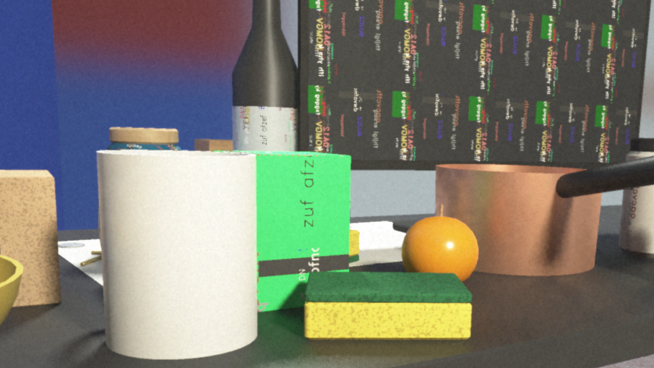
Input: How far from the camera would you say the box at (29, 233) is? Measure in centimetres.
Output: 47 centimeters
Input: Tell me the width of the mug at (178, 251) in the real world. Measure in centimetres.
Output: 8.3 centimeters
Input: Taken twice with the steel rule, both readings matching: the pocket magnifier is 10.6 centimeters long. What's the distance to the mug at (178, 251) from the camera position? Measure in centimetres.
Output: 36.9 centimeters
